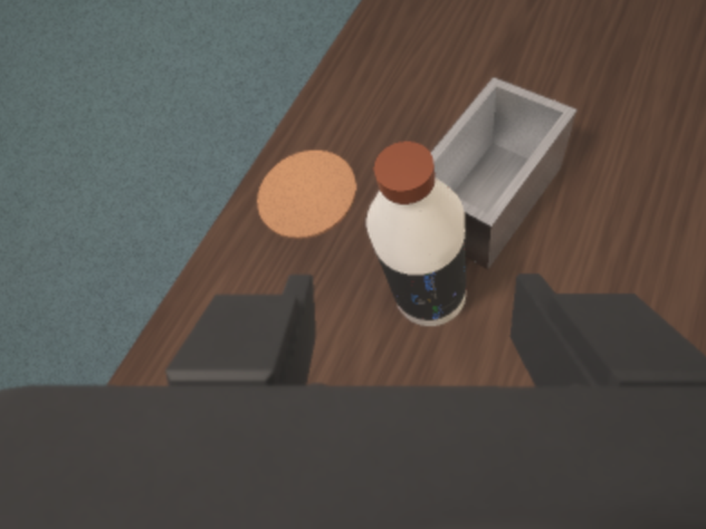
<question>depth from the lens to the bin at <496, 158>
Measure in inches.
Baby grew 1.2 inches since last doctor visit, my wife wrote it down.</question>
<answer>16.7</answer>
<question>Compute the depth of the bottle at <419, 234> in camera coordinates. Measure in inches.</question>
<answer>10.1</answer>
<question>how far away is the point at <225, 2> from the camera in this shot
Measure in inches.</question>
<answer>84.5</answer>
